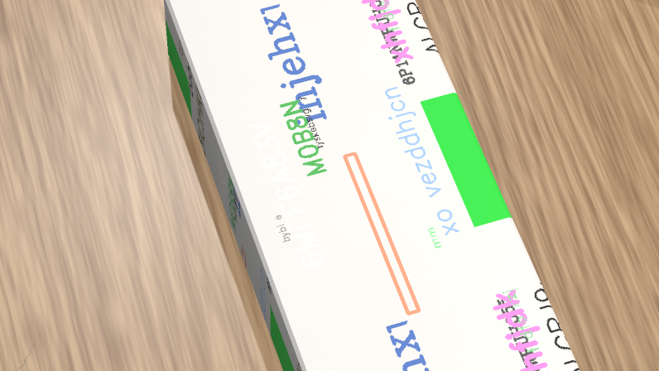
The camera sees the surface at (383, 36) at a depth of 514mm.
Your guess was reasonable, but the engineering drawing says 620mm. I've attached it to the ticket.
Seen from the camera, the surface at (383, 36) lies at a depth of 620mm.
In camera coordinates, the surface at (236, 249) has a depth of 618mm.
